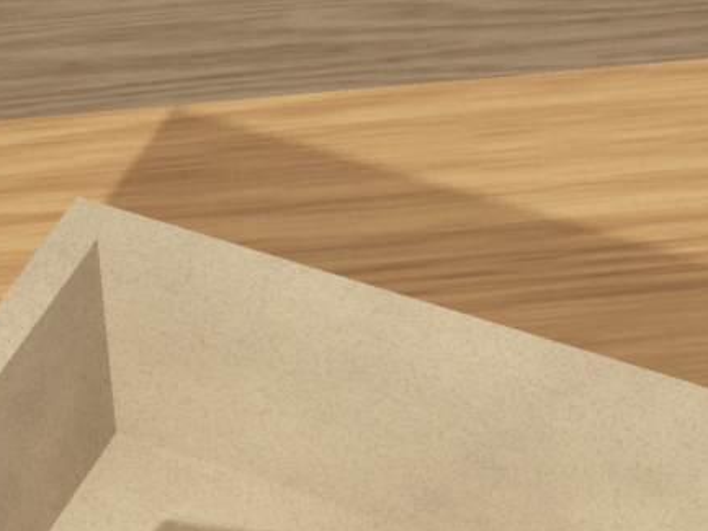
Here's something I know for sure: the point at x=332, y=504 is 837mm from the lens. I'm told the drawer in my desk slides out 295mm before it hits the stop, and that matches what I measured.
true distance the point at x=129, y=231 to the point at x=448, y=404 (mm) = 93
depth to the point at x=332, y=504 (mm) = 837
